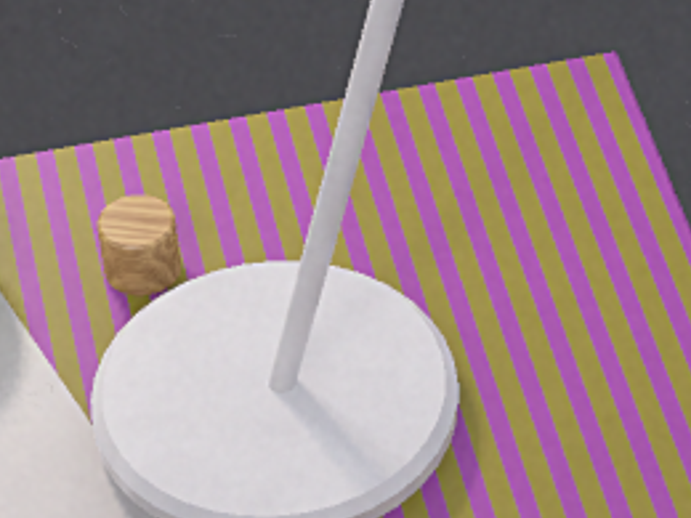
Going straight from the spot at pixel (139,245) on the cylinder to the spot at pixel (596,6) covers 140cm.
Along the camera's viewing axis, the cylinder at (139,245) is 127cm out.
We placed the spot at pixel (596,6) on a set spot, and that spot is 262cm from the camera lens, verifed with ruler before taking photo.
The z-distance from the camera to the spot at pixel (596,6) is 262cm.
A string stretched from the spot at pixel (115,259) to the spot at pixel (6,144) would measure 127cm.
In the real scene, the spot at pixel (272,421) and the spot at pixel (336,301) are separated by 7cm, point to point.
